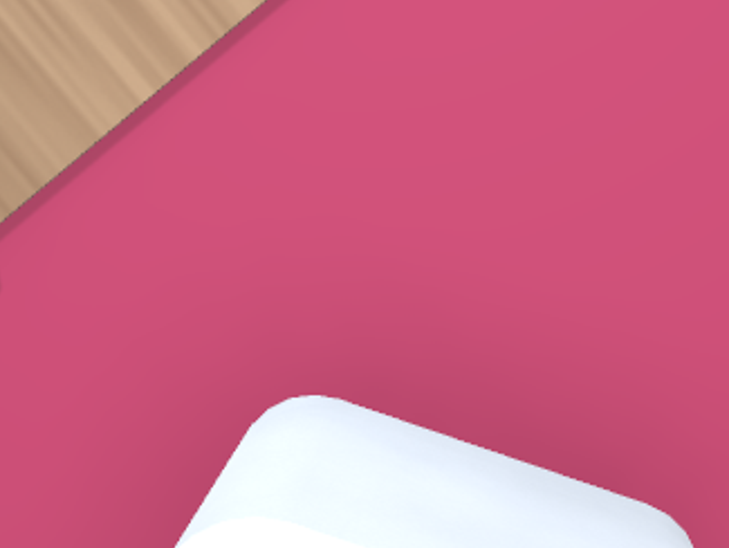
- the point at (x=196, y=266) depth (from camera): 28.7 cm.
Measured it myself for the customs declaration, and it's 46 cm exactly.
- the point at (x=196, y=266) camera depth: 46 cm.
